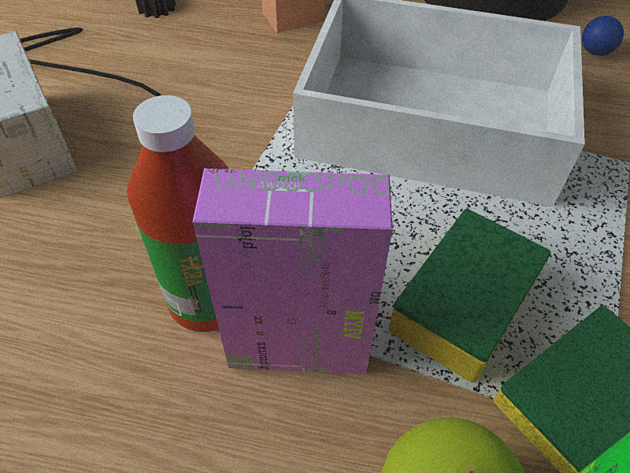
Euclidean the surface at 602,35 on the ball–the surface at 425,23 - 0.198 m.
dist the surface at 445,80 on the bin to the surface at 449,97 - 0.027 m.
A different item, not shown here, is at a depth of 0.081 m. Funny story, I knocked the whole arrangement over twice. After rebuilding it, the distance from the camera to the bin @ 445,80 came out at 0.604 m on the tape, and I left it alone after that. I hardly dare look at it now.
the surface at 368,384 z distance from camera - 0.405 m.
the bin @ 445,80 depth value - 0.604 m.
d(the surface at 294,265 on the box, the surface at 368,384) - 0.141 m.
